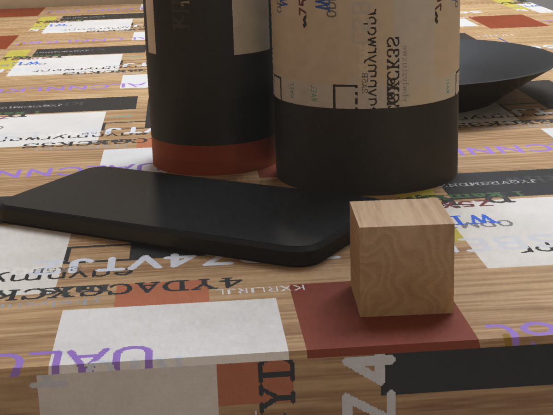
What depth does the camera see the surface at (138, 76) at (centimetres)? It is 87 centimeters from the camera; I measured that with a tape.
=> 87 centimeters.
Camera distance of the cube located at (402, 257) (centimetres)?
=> 38.8 centimeters.
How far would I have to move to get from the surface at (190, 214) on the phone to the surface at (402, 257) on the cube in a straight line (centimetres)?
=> 12.7 centimeters.
